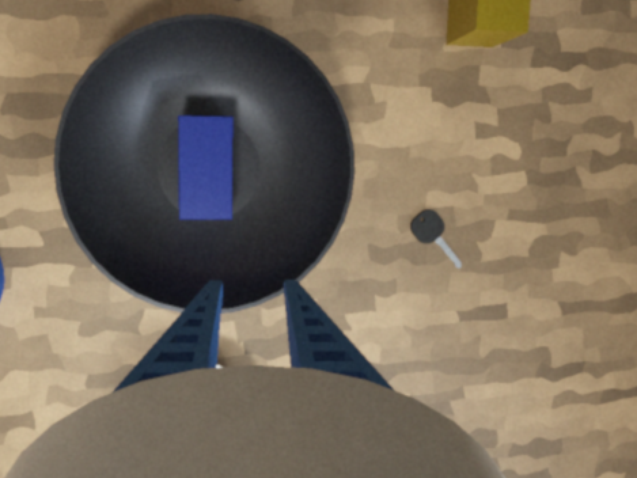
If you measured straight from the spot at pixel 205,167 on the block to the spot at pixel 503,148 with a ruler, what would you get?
25.1 cm
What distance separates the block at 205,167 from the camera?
28.8 cm
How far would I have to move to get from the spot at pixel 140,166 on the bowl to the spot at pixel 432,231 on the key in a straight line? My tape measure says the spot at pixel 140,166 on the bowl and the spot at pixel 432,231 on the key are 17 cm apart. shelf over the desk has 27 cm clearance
17 cm
